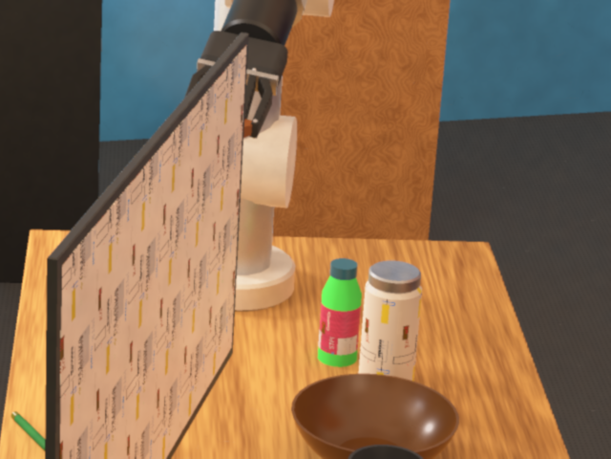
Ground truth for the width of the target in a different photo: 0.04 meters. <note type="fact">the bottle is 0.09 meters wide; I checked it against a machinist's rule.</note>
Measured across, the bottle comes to 0.09 meters.
